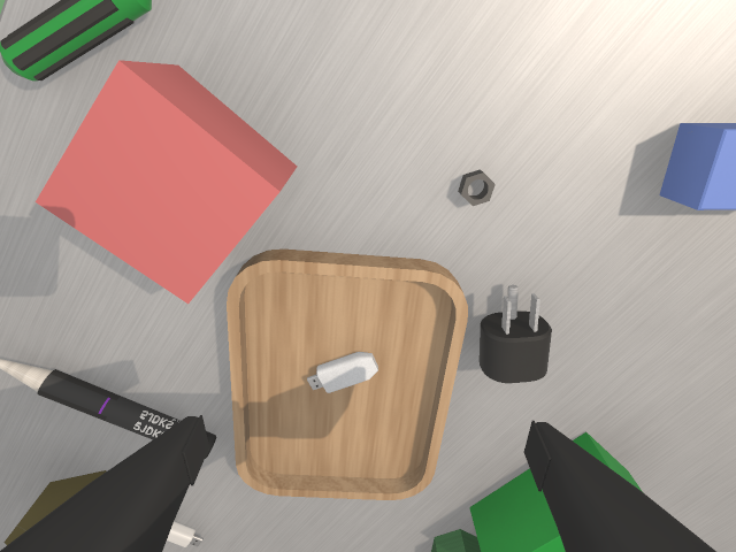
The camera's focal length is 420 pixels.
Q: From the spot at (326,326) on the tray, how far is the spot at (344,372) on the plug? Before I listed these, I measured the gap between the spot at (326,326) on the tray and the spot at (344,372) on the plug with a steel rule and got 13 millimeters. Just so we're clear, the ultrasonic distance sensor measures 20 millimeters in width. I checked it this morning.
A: 13 millimeters.
